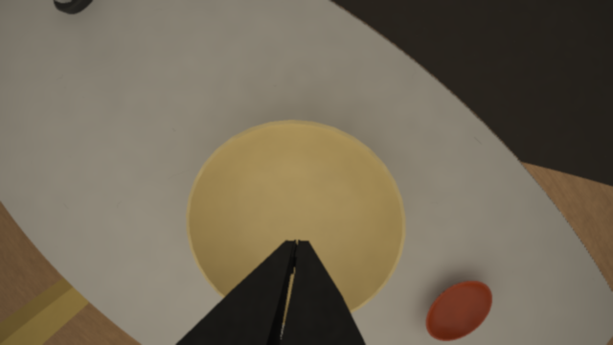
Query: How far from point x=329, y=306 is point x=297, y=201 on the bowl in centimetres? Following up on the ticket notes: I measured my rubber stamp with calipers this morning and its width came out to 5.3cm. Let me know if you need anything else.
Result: 21.2cm
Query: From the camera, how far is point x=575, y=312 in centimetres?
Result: 31.9cm
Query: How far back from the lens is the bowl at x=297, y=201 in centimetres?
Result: 29.5cm
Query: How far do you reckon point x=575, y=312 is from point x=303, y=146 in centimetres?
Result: 54.4cm
